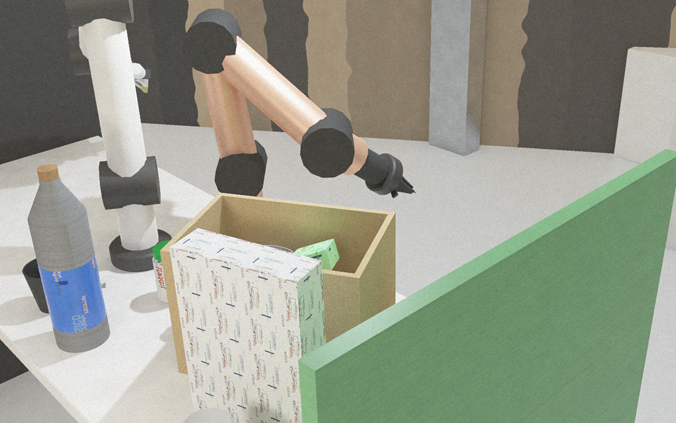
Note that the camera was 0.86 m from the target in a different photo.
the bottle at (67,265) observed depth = 1.23 m
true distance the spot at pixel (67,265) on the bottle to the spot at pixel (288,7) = 2.6 m
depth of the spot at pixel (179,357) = 1.23 m
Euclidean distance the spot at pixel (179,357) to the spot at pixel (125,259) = 0.35 m
